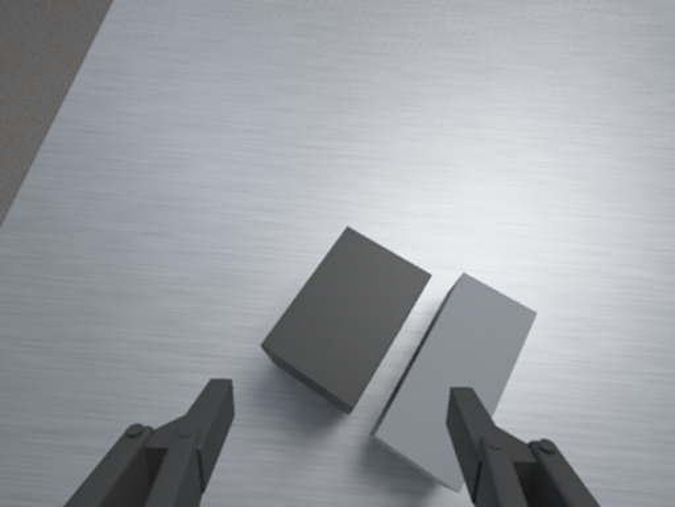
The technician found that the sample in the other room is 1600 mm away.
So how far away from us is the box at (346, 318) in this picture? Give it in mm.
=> Somewhere near 233 mm.
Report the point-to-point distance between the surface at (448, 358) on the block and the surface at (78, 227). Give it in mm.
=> Around 298 mm, point to point.
